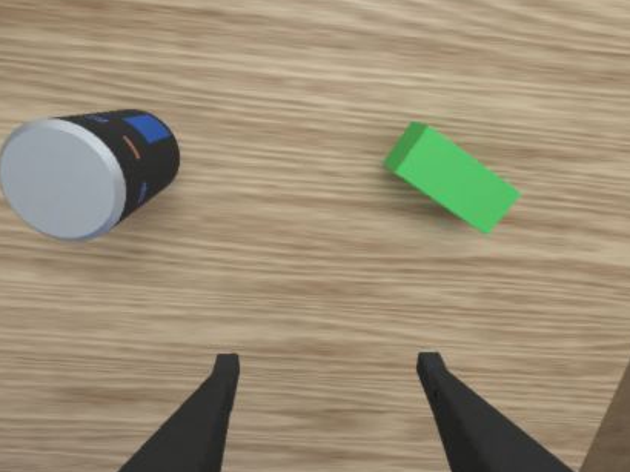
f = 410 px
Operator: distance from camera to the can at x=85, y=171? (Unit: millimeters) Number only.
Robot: 213
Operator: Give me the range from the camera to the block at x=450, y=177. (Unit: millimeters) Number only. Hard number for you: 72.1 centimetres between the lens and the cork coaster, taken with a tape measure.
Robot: 302
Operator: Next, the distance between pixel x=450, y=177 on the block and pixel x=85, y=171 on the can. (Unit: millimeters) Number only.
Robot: 234
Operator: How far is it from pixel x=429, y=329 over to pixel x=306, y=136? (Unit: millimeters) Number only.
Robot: 216
